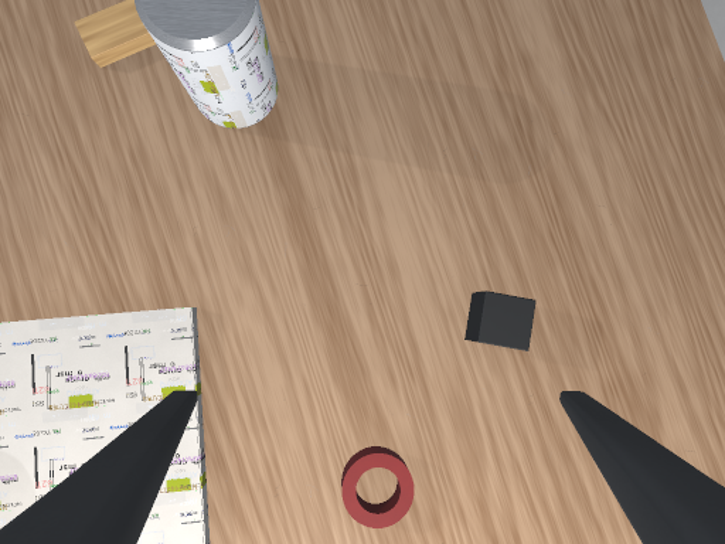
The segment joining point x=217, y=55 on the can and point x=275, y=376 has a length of 22.1 centimeters.
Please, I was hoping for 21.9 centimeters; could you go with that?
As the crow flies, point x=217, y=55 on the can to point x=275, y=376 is 22.1 centimeters.
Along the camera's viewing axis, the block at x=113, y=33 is 37.2 centimeters out.
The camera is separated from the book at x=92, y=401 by 35.1 centimeters.
